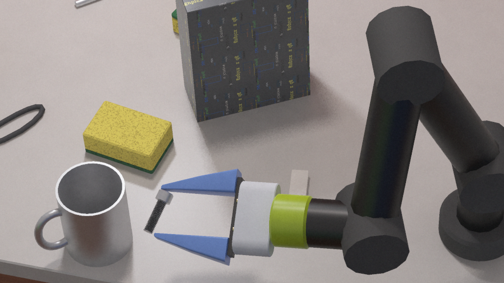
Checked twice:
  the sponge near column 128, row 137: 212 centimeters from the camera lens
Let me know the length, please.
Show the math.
Distance ≈ 212.0 cm (your figure)
Endpoints: (89, 124), (167, 150)
Span in pixels = √((167 - 89)² + (150 - 124)²) = 82 px
Focal length ≈ 1800 px
Actual span = distance · span in pixels / focal length = 212.0 · 82 / 1800 = 9.7 cm
